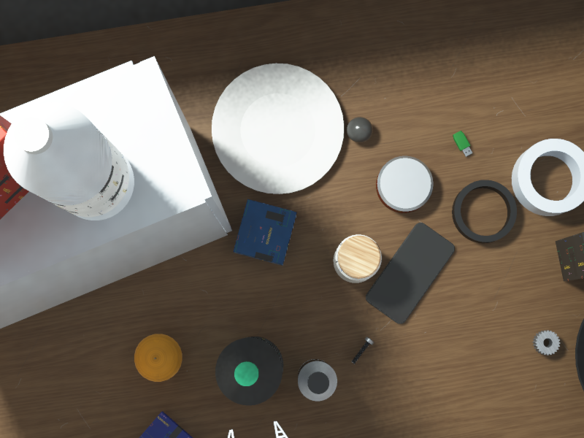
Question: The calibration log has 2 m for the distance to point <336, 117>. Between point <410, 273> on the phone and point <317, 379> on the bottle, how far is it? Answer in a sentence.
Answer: As the crow flies, point <317, 379> on the bottle to point <410, 273> on the phone is 0.31 m.

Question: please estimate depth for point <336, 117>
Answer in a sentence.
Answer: Measured from the camera, point <336, 117> is 2 m away.

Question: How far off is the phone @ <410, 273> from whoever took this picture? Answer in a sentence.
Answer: The distance from the camera to the phone @ <410, 273> is 1.98 m.

